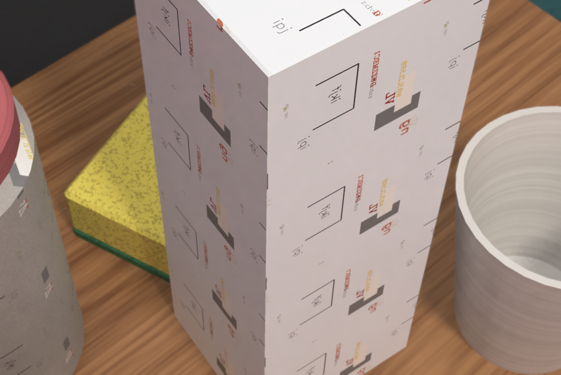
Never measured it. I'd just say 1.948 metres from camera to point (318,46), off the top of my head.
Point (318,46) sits 0.254 metres from the camera.
